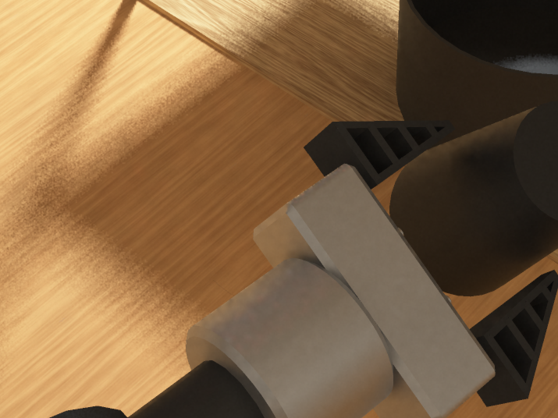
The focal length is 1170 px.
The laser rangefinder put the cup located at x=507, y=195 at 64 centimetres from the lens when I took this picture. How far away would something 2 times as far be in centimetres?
128 centimetres
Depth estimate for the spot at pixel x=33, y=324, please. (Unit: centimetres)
approx. 107 centimetres
